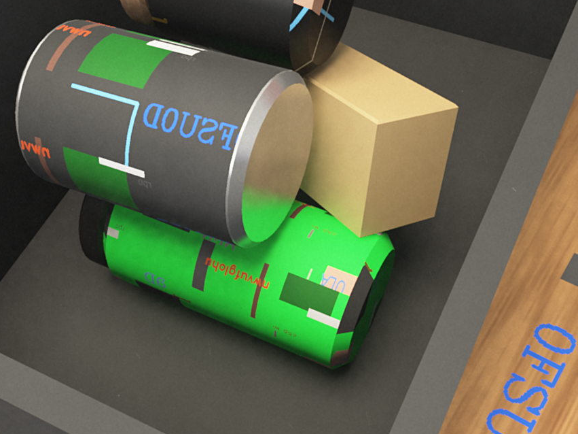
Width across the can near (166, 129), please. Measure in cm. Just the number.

7.1

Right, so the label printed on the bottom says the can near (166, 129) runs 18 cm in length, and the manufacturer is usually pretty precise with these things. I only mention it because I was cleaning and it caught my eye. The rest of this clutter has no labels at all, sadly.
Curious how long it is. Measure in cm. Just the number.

18

